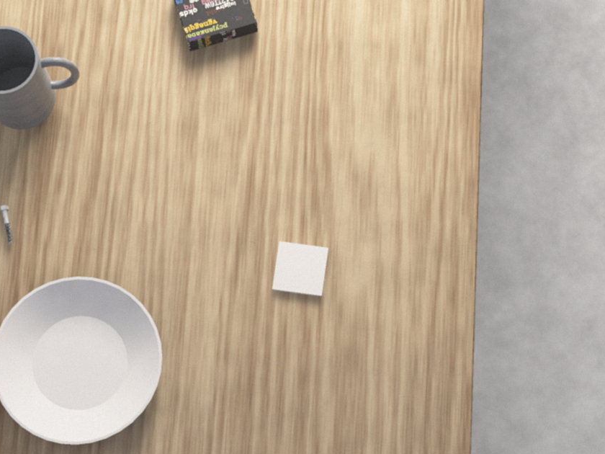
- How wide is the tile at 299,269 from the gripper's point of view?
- 0.2ft
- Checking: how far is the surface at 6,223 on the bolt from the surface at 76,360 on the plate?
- 0.6ft
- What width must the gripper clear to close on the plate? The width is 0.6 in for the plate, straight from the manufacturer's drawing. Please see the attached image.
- I think there's been a mix-up: it looks like 0.6ft, not 0.6 in.
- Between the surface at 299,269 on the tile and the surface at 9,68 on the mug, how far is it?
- 1.4ft
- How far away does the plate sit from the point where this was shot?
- 5.2ft
